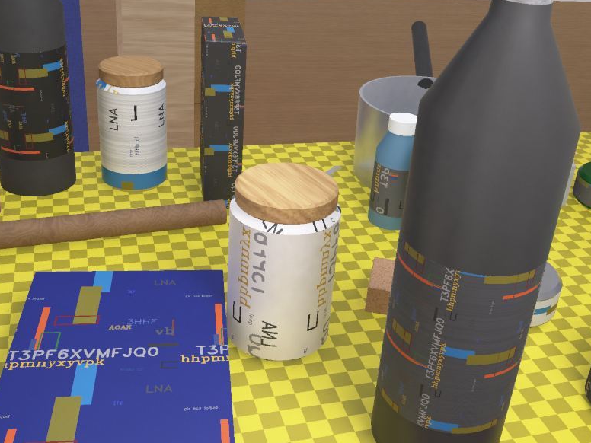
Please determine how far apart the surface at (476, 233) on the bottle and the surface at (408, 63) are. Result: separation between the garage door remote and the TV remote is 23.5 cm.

Around 366.3 cm.

